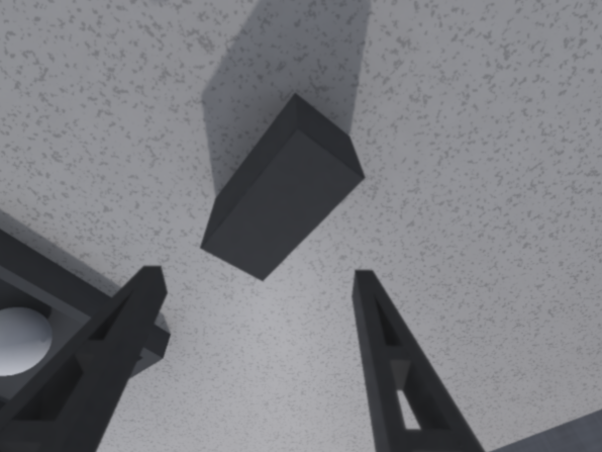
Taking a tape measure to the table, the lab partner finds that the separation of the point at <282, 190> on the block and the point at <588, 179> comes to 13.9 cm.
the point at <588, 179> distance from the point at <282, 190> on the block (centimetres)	13.9
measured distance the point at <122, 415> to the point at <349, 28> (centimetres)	28.8
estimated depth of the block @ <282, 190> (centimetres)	11.7
